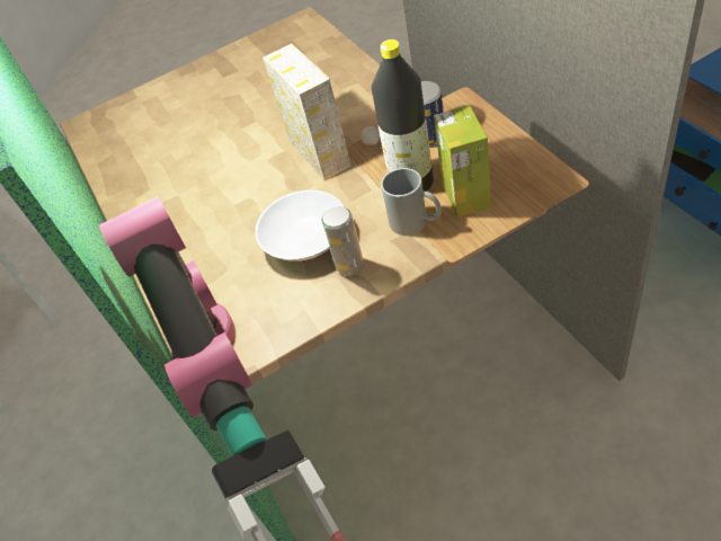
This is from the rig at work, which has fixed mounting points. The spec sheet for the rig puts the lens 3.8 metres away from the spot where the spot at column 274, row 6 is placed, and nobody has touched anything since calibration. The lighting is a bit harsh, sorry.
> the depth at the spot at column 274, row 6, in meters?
3.8 metres
